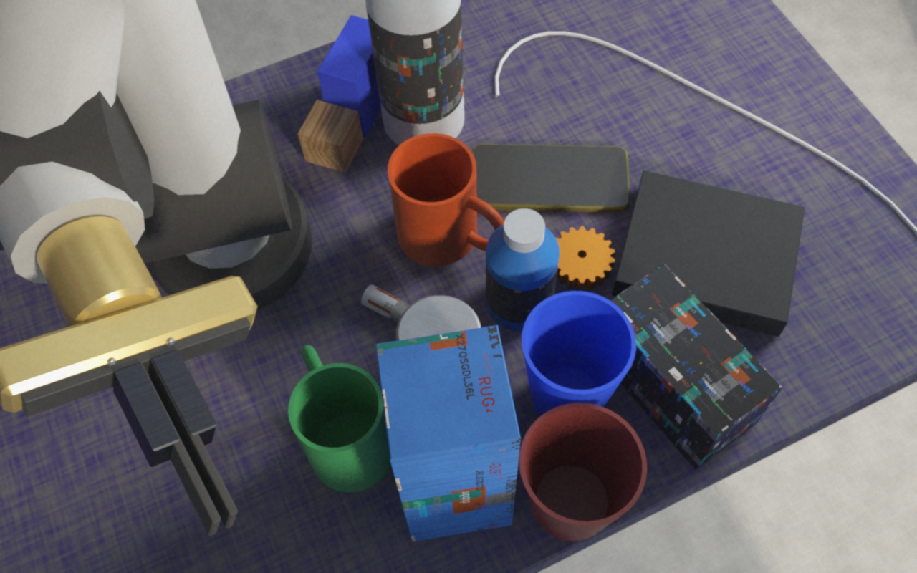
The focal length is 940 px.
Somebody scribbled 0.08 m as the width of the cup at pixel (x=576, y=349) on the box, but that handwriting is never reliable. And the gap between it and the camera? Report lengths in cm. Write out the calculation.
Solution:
Real size ≈ 8.4 cm
Endpoints: (524, 358), (636, 341)
Apparent size = √((636 − 524)² + (358 − 341)²) = 113 px
Distance from the camera = focal length × real size ÷ apparent size = 940 × 8.4 ÷ 113 = 69.9 cm
